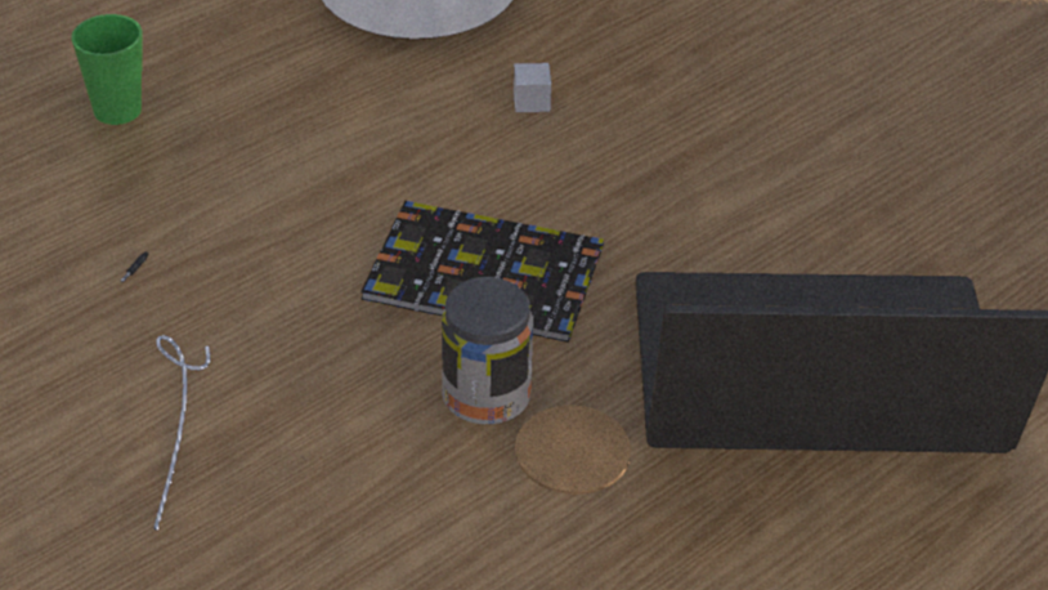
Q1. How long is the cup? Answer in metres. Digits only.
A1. 0.11

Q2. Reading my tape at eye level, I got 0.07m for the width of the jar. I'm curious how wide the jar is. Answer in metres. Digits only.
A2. 0.07

